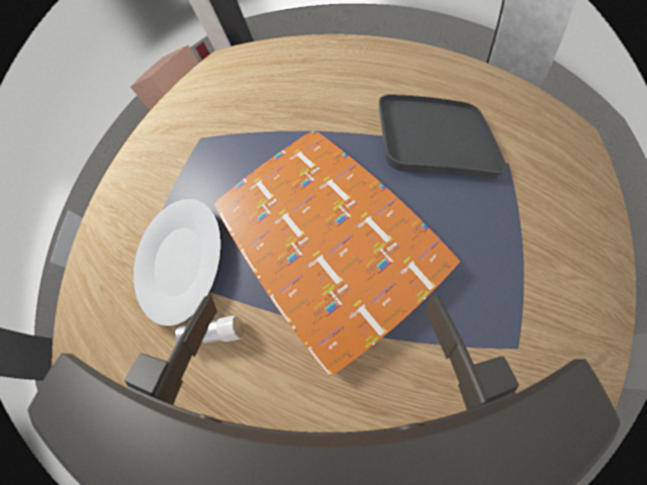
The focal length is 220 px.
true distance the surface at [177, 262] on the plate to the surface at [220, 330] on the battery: 10.6 cm.
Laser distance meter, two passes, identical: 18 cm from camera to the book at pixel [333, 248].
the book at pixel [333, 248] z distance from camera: 18 cm.
